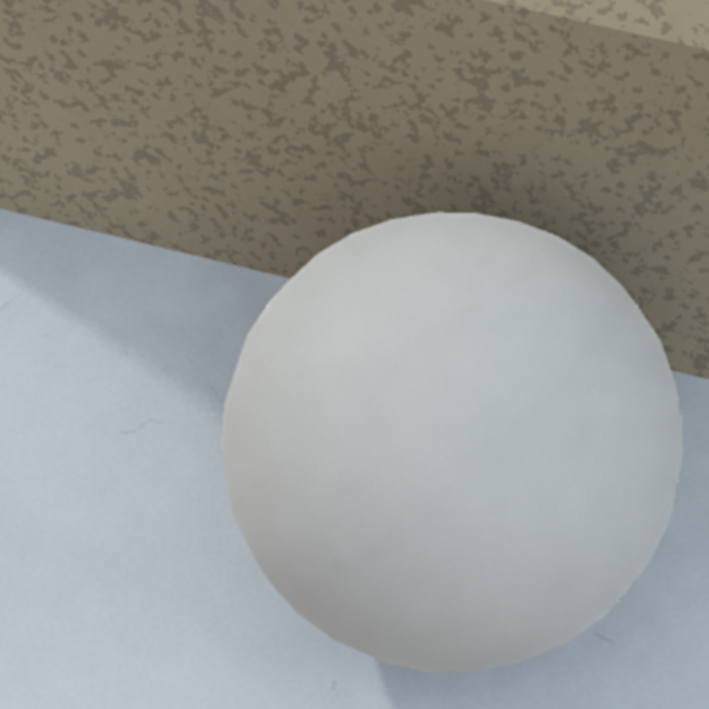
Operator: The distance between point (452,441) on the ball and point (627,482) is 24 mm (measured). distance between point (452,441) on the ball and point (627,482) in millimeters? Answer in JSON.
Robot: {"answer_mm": 24}
